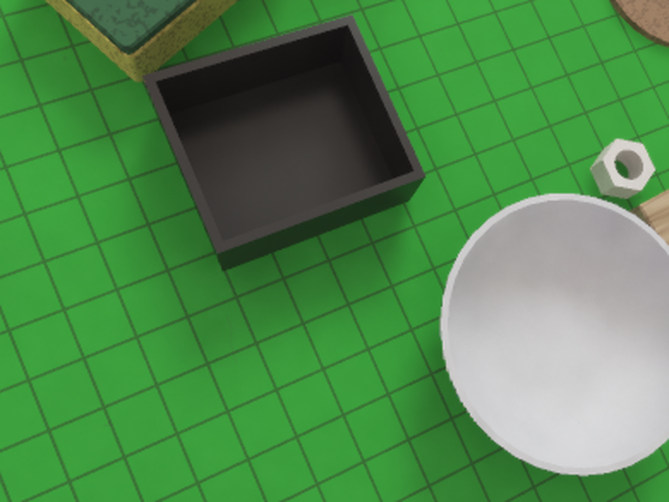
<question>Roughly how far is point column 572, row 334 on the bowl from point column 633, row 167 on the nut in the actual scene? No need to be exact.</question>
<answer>Roughly 0.1 m.</answer>
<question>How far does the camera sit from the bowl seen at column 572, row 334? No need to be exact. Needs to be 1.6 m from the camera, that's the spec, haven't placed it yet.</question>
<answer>Roughly 0.31 m.</answer>
